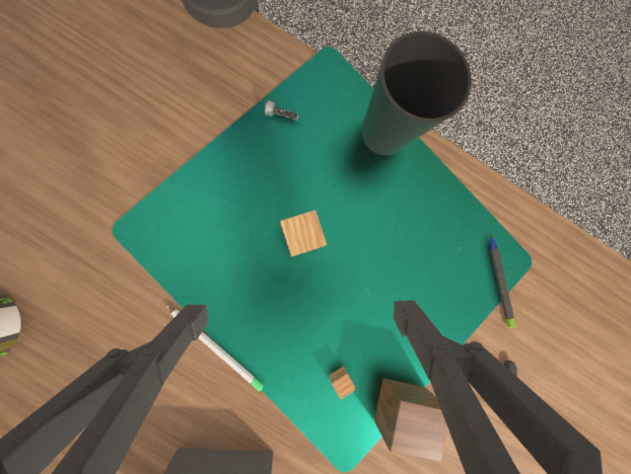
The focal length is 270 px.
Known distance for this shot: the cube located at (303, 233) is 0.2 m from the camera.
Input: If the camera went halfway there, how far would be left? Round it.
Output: 0.1 m.
